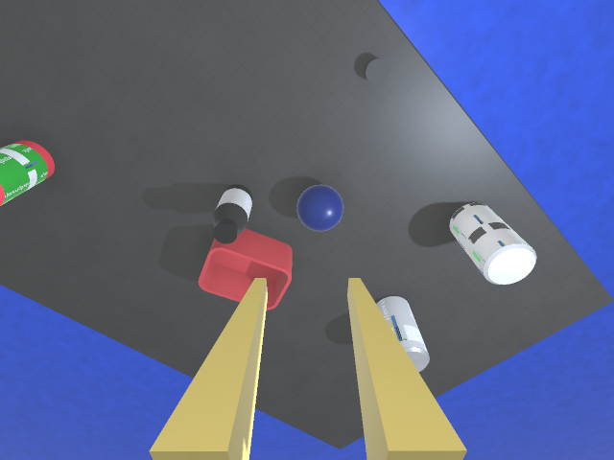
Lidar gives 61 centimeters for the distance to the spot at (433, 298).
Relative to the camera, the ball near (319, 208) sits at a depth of 43.9 centimeters.
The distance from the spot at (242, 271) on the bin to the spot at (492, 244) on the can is 37.9 centimeters.
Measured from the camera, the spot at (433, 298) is 61 centimeters away.
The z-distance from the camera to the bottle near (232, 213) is 42.2 centimeters.
